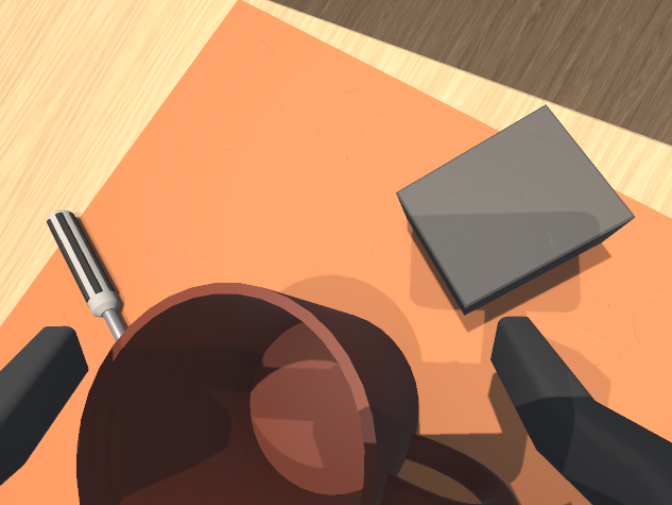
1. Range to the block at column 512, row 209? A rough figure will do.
16 cm
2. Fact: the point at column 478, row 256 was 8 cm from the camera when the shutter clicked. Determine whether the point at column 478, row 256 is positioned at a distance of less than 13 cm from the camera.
yes
